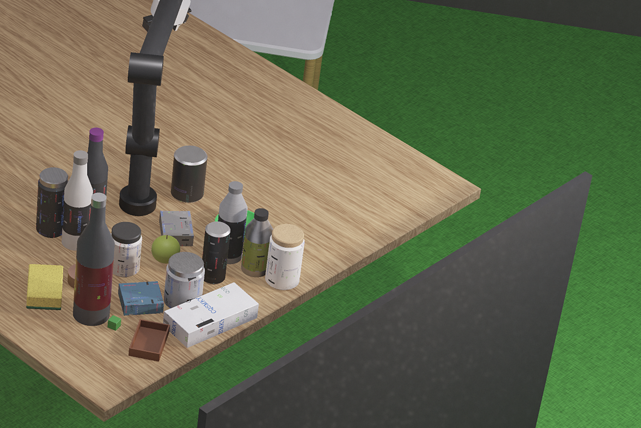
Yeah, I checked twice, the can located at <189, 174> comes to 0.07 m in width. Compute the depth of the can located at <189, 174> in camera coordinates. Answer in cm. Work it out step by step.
True span ~ 7.0 cm (from the question)
Endpoints: (172, 172), (205, 175)
Span in pixels = sqrt((205 - 172)**2 + (175 - 172)**2) = 33 px
Focal length ~ 2250 px
Depth = focal length * true span / span in pixels = 2250 * 7.0 / 33 = 477.3 cm
